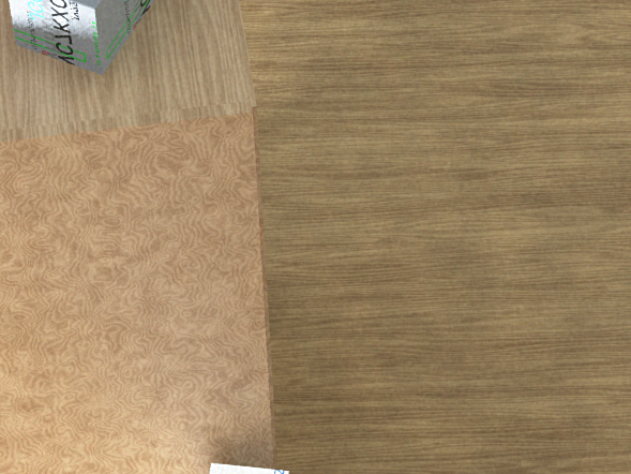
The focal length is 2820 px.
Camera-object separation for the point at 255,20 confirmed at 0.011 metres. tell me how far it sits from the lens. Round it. 0.011 metres can't be right. It looks like about 2.8 metres.
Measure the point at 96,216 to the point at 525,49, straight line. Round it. About 0.8 metres
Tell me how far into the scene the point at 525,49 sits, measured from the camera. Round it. About 2.7 metres
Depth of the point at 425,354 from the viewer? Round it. About 2.5 metres
